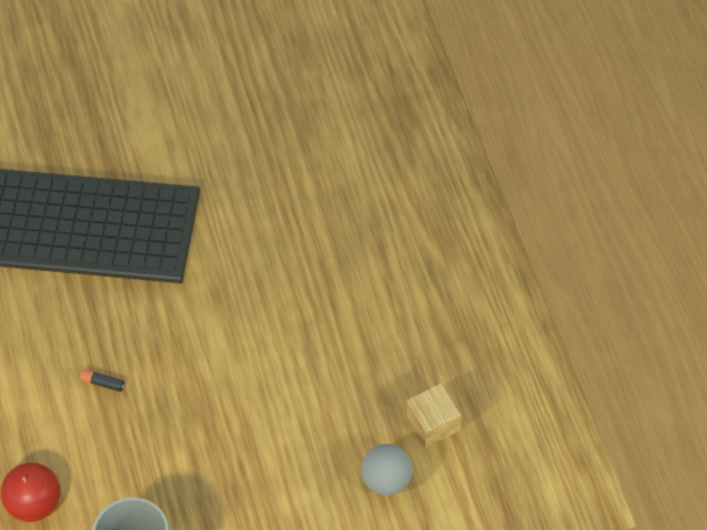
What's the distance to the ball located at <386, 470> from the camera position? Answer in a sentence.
It's roughly 2.03 m from the lens.
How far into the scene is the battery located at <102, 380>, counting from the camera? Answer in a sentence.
The depth is 2.14 m.
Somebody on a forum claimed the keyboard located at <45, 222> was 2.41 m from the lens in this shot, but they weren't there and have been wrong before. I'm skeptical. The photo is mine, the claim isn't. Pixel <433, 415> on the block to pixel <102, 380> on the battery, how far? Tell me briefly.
0.39 m or so.
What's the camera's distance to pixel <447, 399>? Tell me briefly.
2.08 m or so.
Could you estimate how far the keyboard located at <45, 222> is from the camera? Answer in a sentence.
That's 2.24 m.
